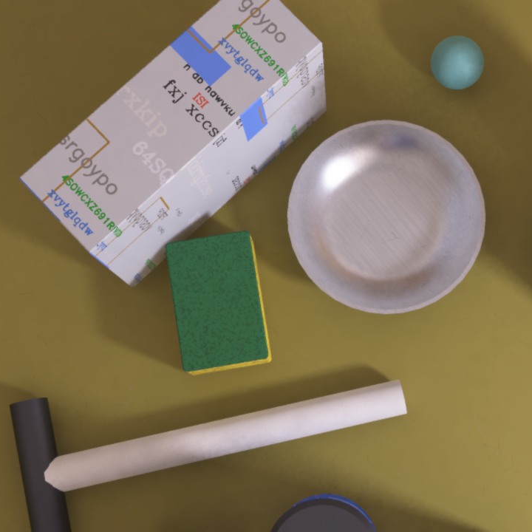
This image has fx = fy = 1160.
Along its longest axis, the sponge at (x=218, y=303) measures 10 centimetres.
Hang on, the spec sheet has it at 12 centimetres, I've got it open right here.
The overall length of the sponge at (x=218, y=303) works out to 12 centimetres.
